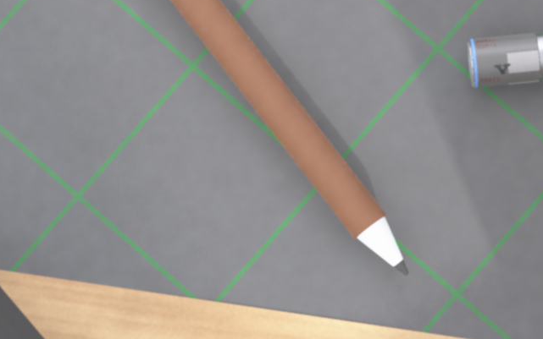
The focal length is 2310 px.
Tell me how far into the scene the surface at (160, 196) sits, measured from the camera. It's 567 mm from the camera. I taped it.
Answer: 567 mm
